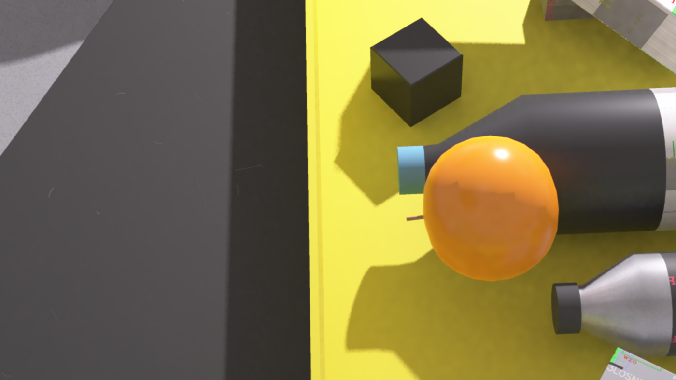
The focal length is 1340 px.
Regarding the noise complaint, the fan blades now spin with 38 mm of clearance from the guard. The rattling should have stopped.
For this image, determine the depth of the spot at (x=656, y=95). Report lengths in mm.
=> It's roughly 811 mm from the lens.
